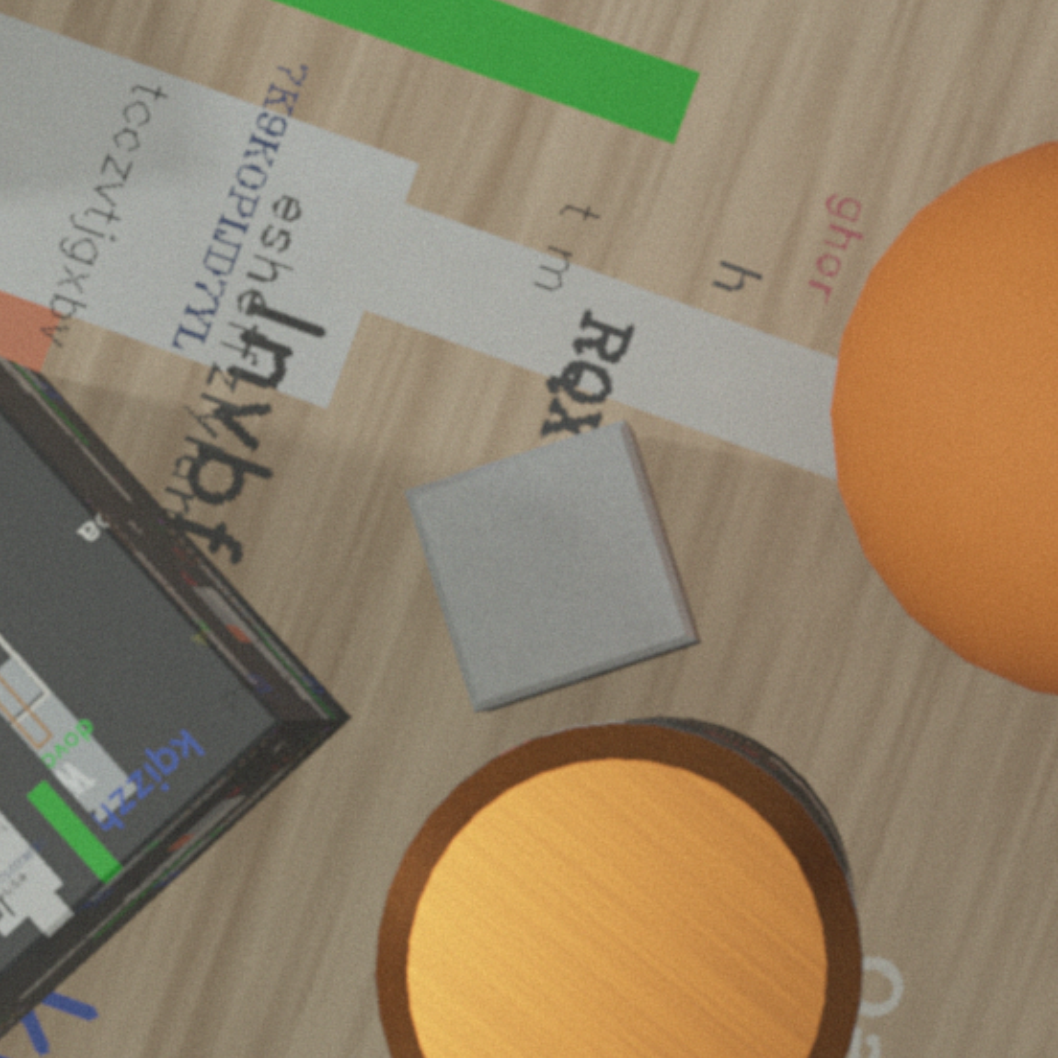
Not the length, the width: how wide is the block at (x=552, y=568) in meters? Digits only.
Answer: 0.032
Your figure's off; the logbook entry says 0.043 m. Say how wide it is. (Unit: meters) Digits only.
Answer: 0.043
